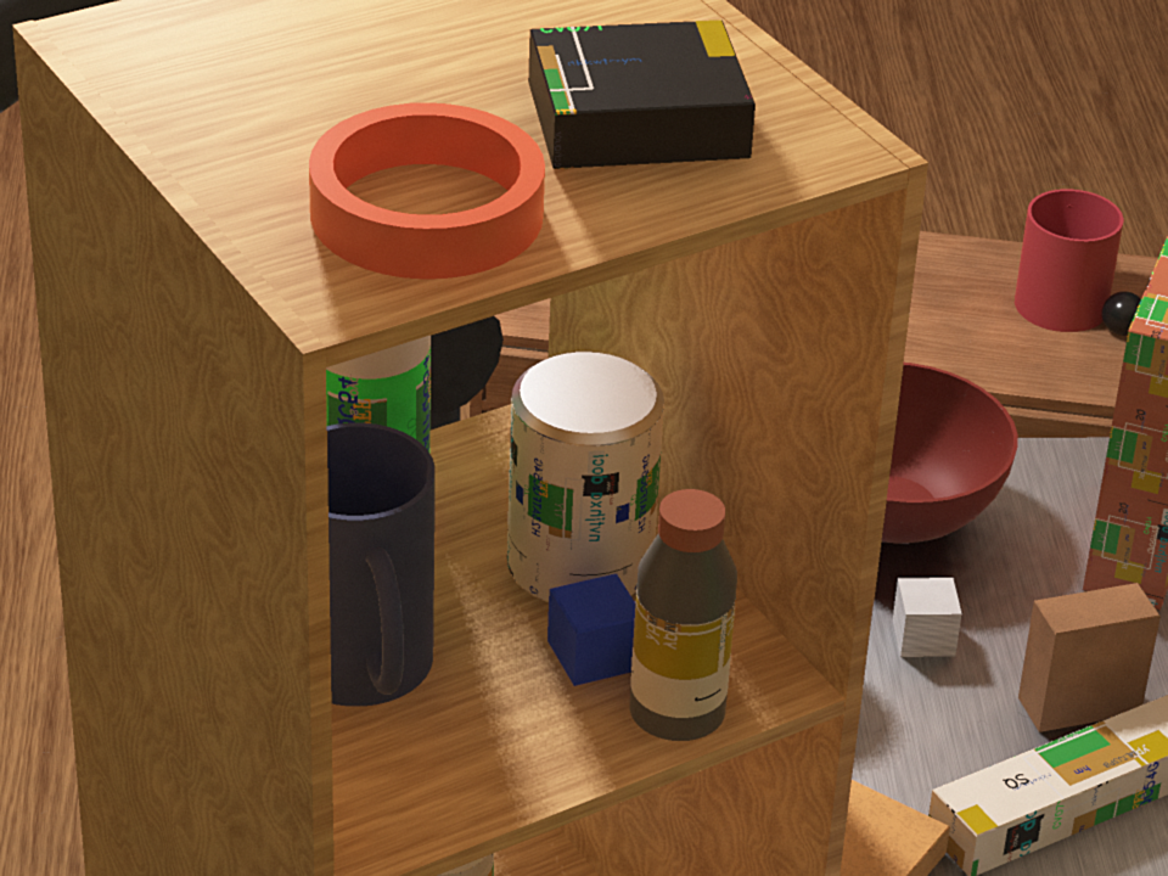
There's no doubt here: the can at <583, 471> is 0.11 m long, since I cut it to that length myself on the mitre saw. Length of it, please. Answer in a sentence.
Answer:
It's 0.11 m long.
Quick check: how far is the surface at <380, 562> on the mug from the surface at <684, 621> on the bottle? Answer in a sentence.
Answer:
It comes to 0.14 m.
